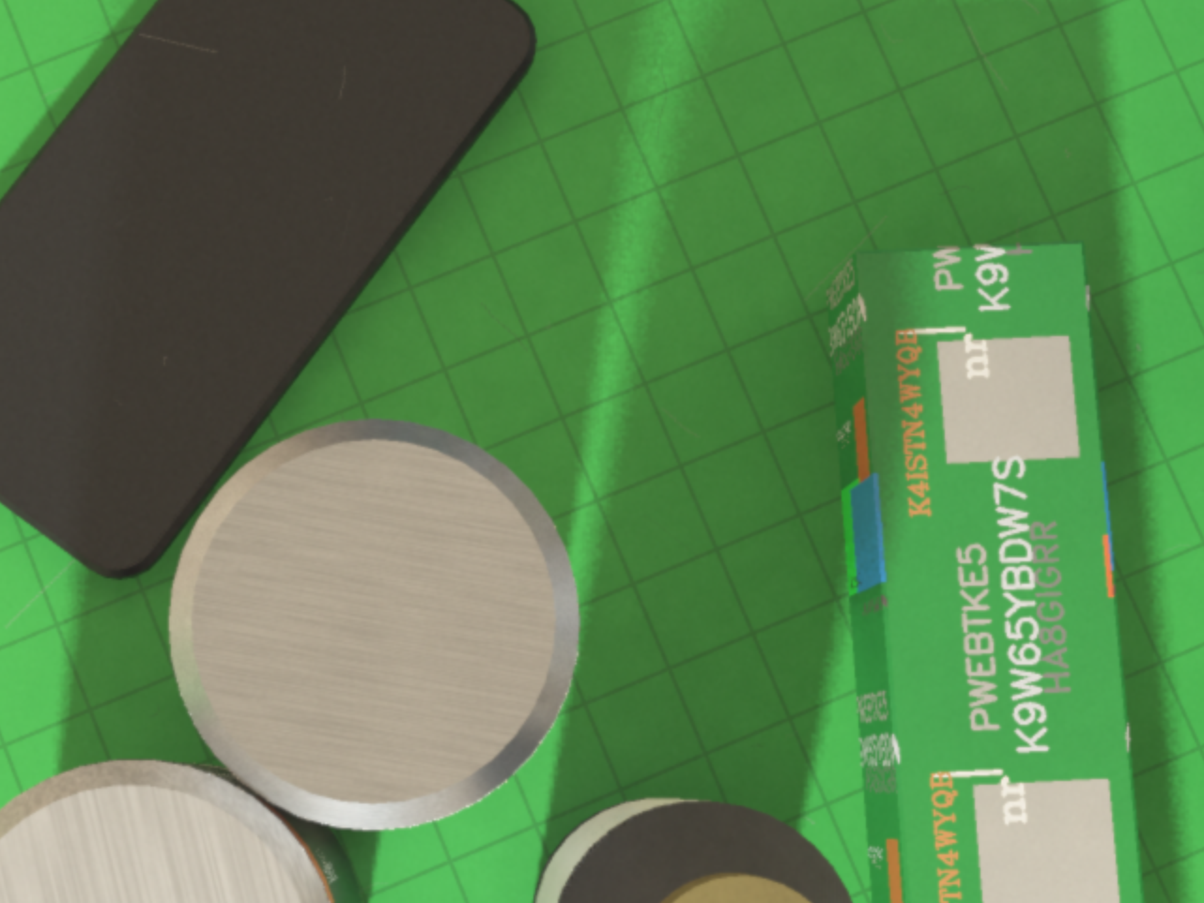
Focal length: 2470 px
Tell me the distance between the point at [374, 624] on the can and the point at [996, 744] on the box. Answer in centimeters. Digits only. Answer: 14.4
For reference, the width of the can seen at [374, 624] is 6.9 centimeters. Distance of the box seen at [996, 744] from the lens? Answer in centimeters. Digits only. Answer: 50.2
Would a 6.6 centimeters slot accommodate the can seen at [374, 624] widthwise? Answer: nope
